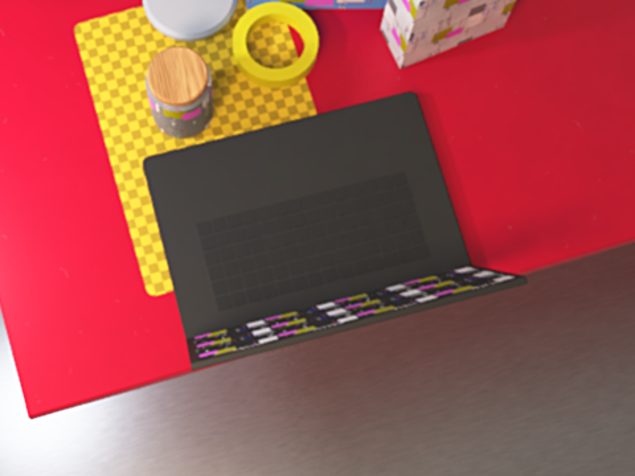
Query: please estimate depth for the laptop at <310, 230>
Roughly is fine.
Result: 1.5 meters
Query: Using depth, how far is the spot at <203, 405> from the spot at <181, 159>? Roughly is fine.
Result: 0.8 meters
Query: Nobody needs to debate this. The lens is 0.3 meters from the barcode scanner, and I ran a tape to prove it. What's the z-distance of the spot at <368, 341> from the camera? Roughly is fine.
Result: 2.2 meters
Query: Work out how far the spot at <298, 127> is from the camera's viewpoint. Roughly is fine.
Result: 1.5 meters
